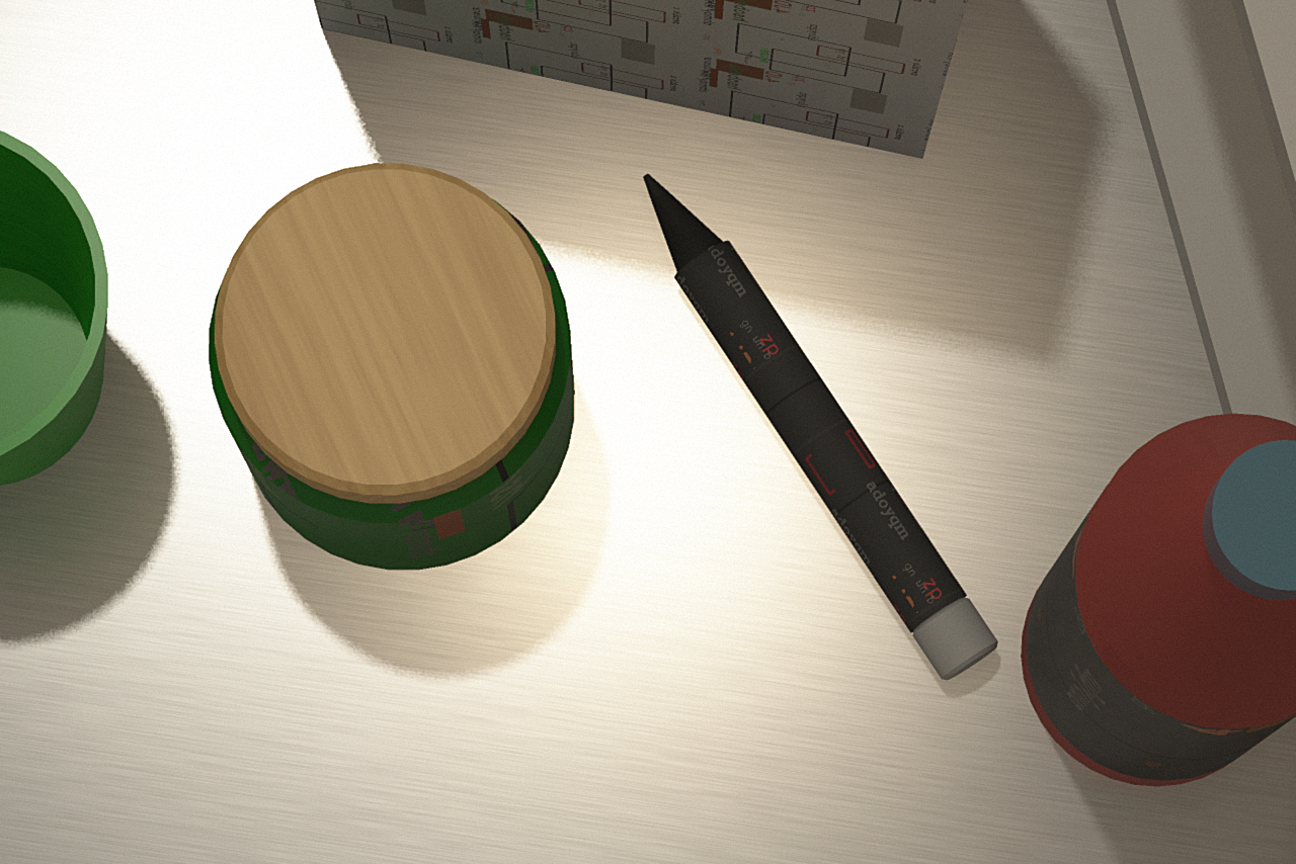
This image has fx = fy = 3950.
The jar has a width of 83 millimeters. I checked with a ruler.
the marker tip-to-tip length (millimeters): 147
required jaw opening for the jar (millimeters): 83
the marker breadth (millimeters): 16
